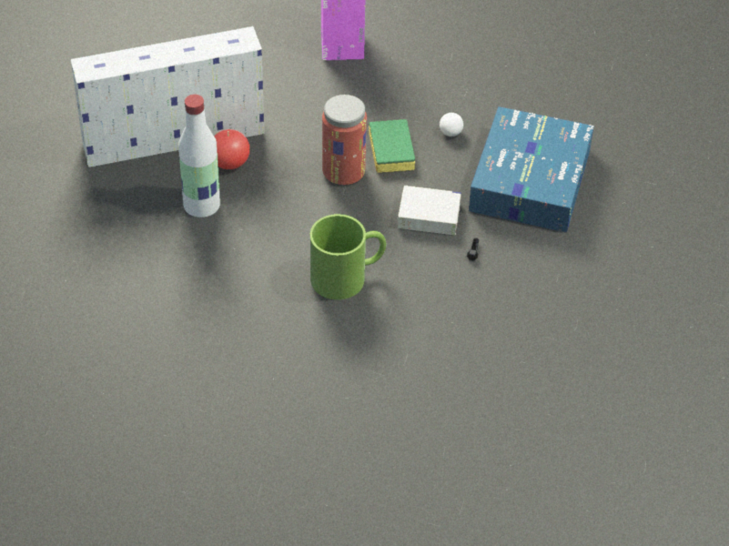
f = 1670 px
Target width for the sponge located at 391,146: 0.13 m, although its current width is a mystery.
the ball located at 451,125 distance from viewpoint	2.83 m
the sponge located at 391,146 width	0.07 m
